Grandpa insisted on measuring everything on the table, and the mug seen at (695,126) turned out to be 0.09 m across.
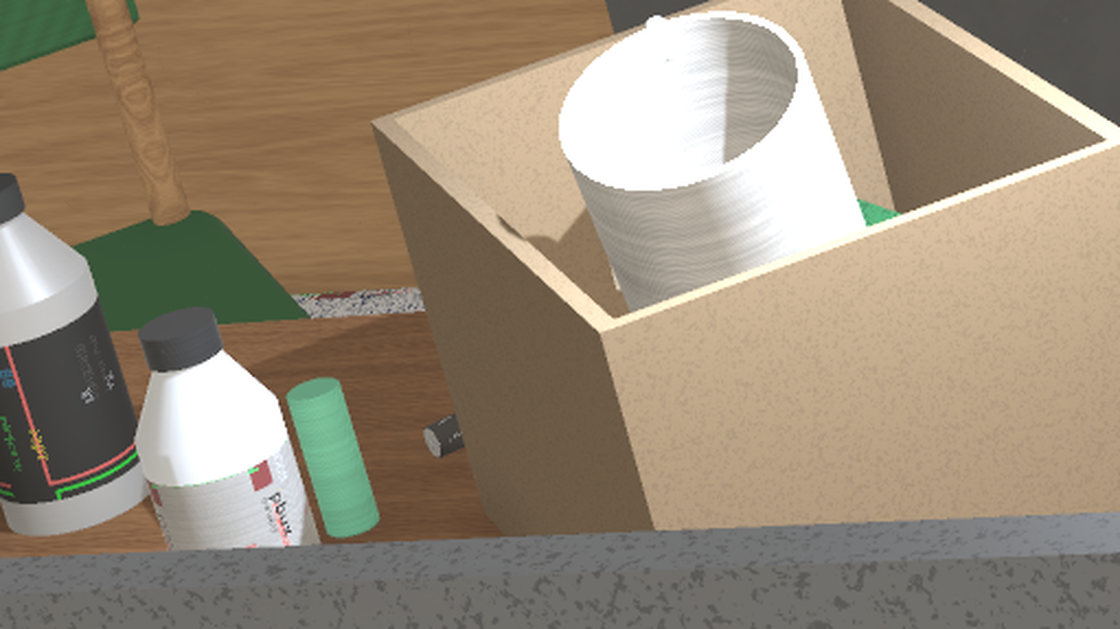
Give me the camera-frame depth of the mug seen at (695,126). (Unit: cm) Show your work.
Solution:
Actual size: about 9.0 cm, as given
Edge pixels: (580, 188), (818, 100)
Size in pixels = sqrt((818 - 580)^2 + (188 - 100)^2) = 254 px
Focal length: about 5600 px
Distance = focal length * actual size / size in pixels = 5600 * 9.0 / 254 = 198.4 cm
